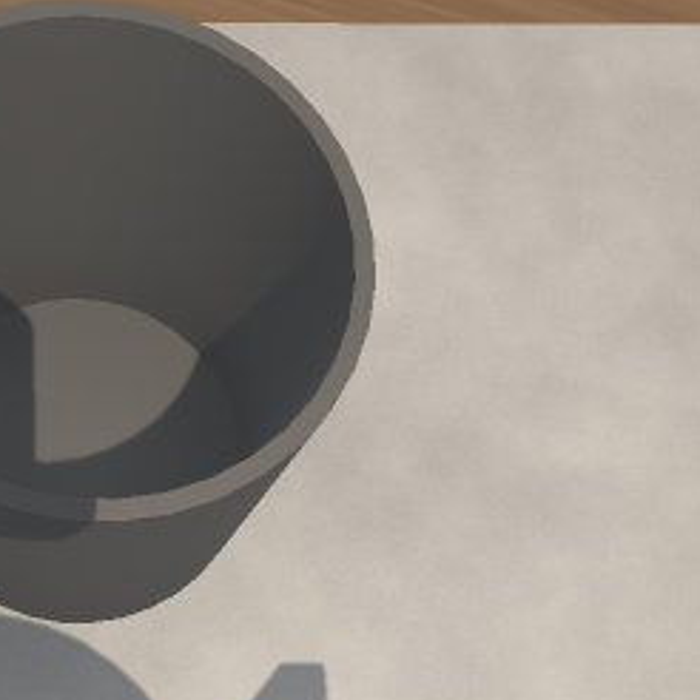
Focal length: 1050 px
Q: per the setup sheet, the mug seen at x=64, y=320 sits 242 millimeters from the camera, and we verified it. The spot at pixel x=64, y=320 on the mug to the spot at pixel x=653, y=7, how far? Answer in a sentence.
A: I get 193 millimeters.
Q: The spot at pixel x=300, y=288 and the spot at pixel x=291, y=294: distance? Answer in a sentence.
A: It comes to 5 millimeters.
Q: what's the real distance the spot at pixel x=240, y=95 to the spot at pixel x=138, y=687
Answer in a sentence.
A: It comes to 126 millimeters.
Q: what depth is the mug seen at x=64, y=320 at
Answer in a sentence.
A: The depth is 242 millimeters.
